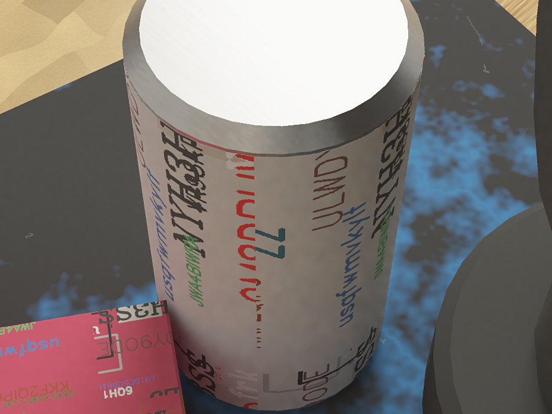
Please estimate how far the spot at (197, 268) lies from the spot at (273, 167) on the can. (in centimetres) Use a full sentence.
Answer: Between the spot at (273, 167) on the can and the spot at (197, 268), the distance is 4.9 cm.
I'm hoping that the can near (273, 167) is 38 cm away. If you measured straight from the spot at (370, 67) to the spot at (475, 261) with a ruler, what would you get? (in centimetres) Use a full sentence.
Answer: Taking depth into account, the spot at (370, 67) and the spot at (475, 261) are 9.5 cm apart.
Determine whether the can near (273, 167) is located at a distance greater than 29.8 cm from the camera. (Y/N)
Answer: N
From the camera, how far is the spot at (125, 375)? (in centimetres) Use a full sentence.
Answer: In camera coordinates, the spot at (125, 375) has a depth of 28.5 cm.
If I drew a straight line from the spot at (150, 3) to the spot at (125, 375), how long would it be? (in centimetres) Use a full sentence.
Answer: A straight line from the spot at (150, 3) to the spot at (125, 375) would be 9.5 cm long.
